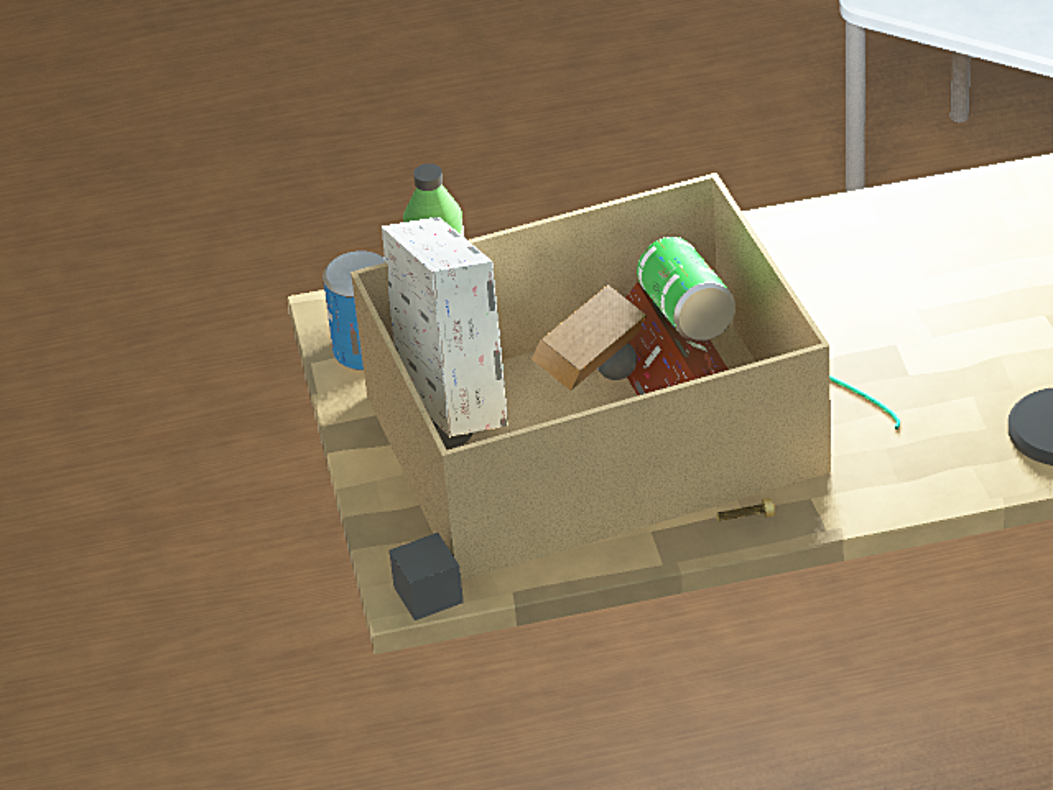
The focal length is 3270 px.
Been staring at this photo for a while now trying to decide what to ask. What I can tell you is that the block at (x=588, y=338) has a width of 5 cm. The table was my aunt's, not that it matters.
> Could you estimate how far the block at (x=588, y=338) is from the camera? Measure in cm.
289 cm
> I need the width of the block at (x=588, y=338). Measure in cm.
5 cm
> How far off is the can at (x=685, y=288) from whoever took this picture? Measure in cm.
288 cm
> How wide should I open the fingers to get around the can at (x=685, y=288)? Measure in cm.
6 cm
